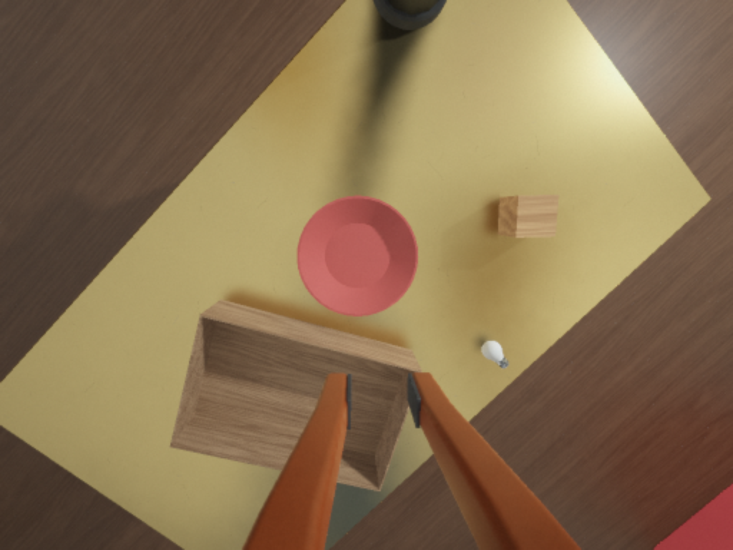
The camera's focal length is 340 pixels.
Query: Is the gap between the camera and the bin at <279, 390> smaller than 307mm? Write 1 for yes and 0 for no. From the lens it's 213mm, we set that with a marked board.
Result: 1
